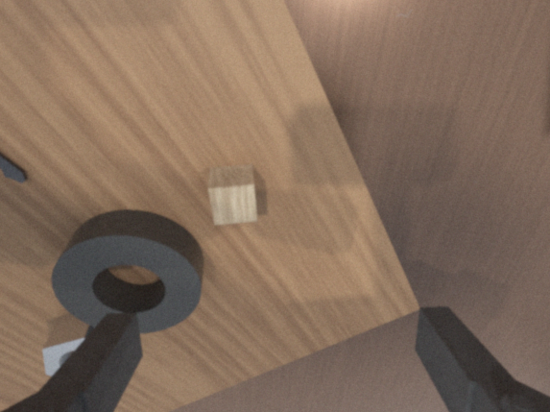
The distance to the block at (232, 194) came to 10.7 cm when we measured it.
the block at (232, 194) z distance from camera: 10.7 cm.
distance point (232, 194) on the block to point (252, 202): 0.7 cm.
